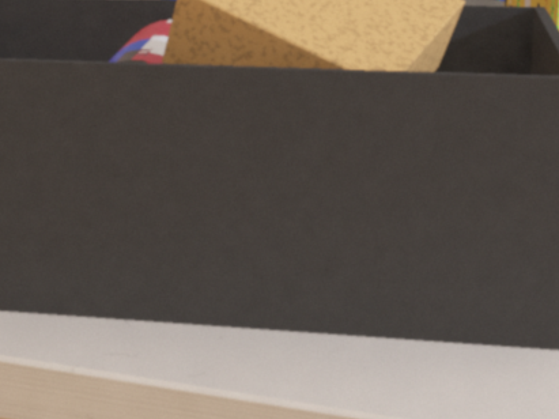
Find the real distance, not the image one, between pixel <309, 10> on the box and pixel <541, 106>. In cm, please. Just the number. 12.6
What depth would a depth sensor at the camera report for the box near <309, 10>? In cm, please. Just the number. 58.3
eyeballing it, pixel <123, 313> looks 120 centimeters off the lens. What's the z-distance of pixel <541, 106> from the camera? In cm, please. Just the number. 51.9
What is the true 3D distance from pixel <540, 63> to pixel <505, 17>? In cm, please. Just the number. 9.2
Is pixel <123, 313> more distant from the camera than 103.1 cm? No
